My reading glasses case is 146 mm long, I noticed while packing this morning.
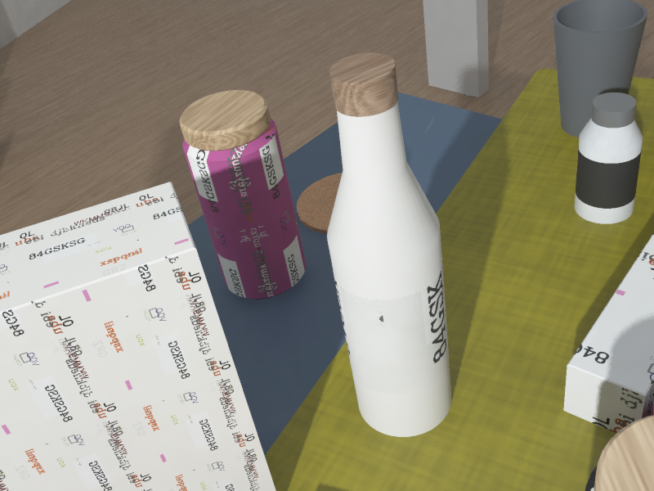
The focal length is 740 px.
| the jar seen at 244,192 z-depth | 507 mm. |
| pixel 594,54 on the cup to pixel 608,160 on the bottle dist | 123 mm. |
